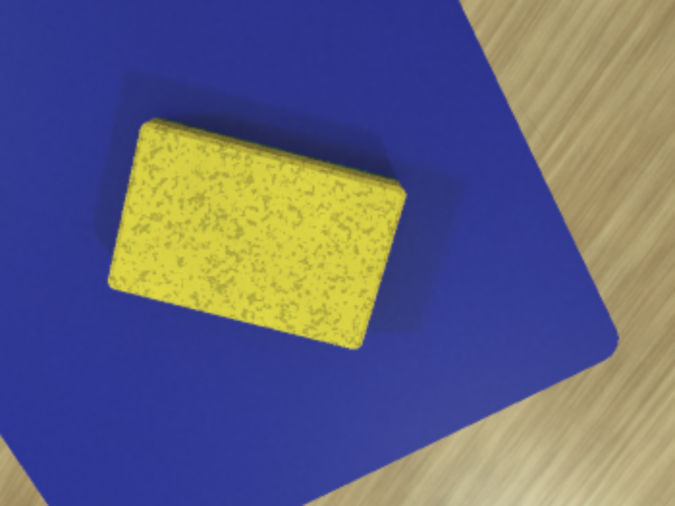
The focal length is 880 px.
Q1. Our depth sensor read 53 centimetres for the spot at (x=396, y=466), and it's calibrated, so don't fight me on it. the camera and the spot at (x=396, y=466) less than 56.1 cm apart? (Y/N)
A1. Y

